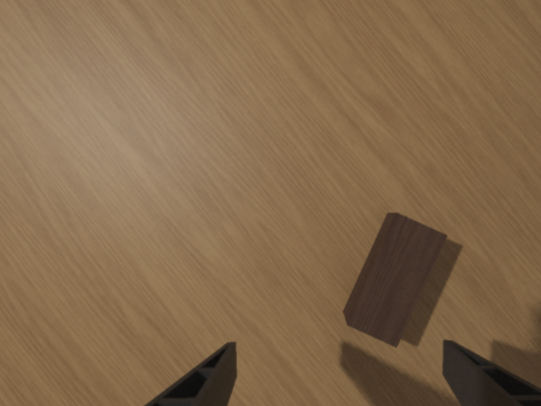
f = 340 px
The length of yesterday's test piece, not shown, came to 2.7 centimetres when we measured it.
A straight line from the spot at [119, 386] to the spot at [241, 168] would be 14 centimetres long.
